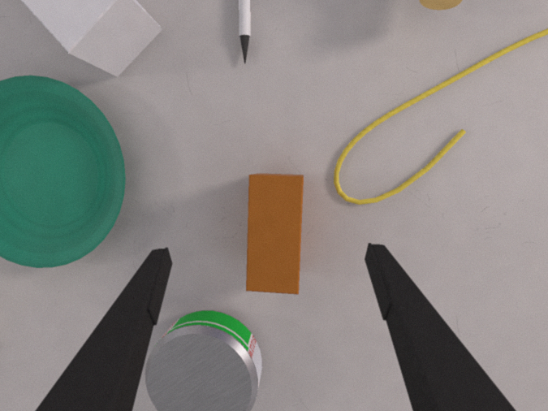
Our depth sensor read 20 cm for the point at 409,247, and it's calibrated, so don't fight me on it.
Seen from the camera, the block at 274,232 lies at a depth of 16.6 cm.
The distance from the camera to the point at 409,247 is 20 cm.
